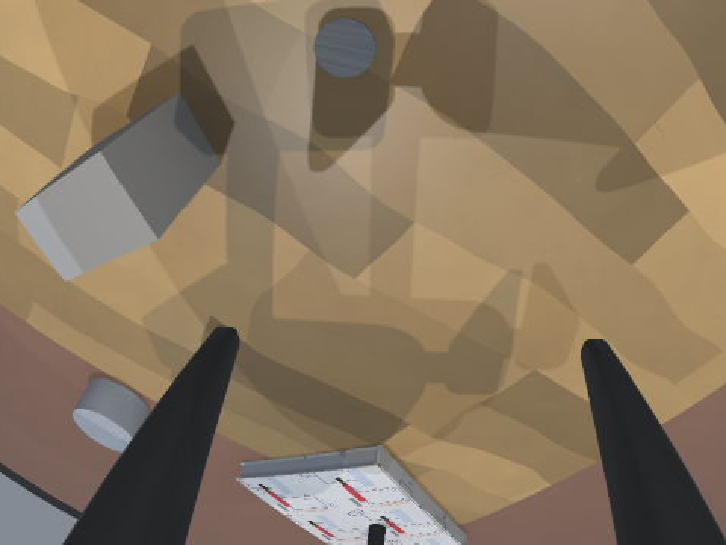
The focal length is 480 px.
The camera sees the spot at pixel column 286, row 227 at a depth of 7.6 inches.
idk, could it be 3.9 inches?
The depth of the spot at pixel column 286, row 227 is 7.6 inches.
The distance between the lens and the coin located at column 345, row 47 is 5.6 inches.
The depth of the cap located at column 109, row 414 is 10.8 inches.
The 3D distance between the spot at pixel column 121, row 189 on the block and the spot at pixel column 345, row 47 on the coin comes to 3.3 inches.
